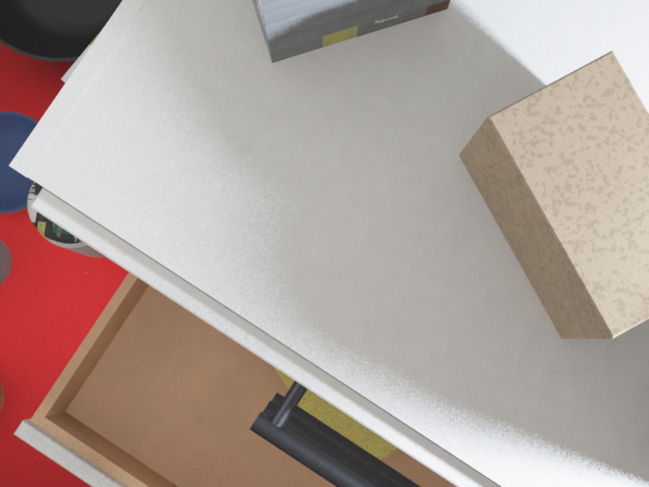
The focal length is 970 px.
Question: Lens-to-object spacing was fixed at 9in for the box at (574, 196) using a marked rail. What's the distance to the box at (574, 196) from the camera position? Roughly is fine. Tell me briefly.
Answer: The stated value is 9in.

